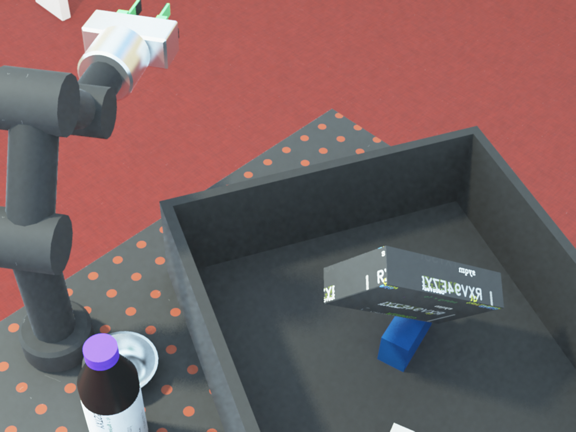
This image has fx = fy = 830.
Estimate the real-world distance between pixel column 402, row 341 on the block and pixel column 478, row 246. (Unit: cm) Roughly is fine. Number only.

21

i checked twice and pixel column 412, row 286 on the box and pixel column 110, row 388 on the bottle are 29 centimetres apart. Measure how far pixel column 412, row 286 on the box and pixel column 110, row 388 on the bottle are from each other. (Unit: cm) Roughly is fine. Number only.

29

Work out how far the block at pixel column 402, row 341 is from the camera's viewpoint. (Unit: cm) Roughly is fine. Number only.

89

